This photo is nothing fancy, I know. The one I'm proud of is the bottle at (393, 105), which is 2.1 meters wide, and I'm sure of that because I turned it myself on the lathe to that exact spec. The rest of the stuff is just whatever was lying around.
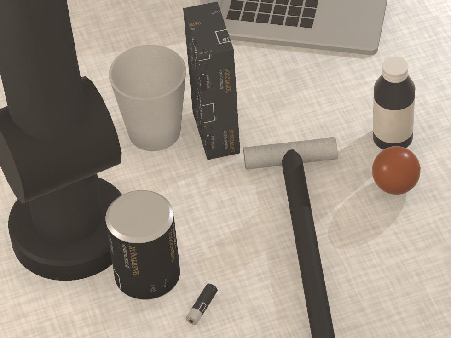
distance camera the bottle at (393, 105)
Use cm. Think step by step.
2.1 meters can't be right, so I'll go by the picture.
True size ~ 4.8 cm
Edges: (373, 102), (414, 103)
Apparent size = sqrt((414 - 373)**2 + (103 - 102)**2) = 41 px
Focal length ~ 1710 px
Distance = focal length * true size / apparent size = 1710 * 4.8 / 41 = 200.2 cm
